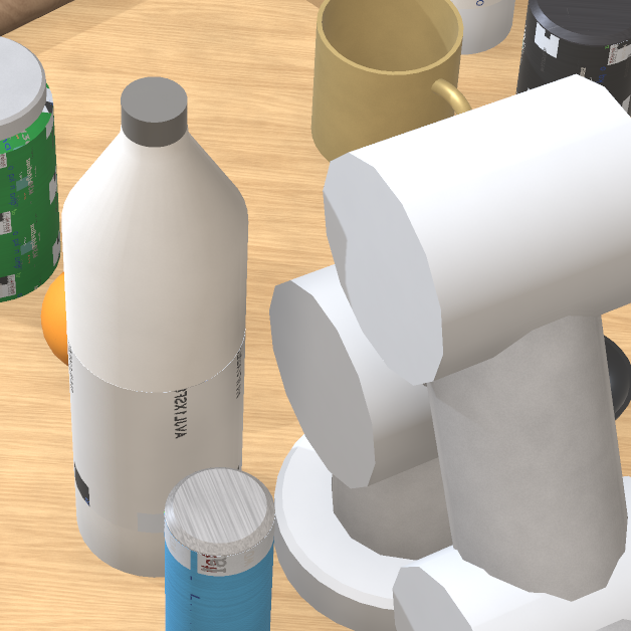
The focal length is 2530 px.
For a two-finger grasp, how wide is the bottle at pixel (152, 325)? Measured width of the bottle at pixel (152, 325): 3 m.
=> That 3 m doesn't fit this picture. I'd estimate 3 in.
